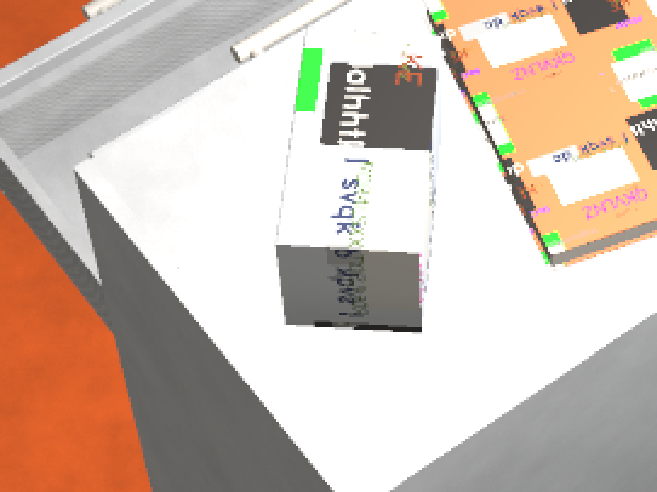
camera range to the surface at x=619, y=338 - 46.3 inches
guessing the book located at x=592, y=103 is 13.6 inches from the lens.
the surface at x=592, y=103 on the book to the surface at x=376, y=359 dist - 7.2 inches
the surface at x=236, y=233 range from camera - 48 inches
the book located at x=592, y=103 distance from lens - 48.5 inches
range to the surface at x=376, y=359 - 46.3 inches
